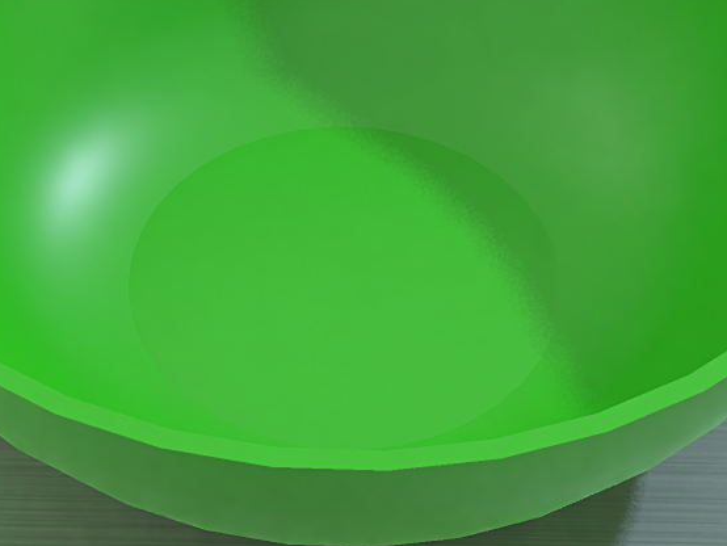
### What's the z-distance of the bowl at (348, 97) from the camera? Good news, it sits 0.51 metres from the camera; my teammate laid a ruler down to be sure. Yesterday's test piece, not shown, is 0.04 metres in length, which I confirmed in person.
That's 0.51 metres.

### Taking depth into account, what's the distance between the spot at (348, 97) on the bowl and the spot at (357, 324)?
0.04 metres

